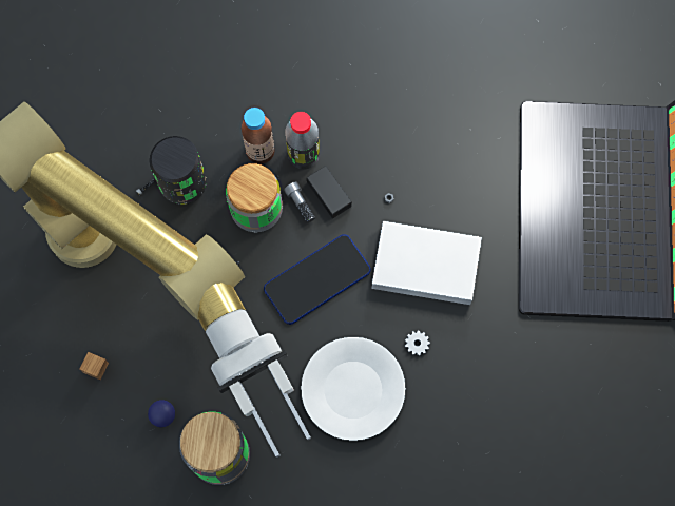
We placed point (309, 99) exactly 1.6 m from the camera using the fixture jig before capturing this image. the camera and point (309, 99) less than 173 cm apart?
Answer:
yes
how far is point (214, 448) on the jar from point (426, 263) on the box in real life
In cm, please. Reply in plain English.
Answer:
I get 35 cm.
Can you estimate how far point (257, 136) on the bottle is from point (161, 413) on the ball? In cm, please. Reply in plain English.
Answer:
I get 34 cm.
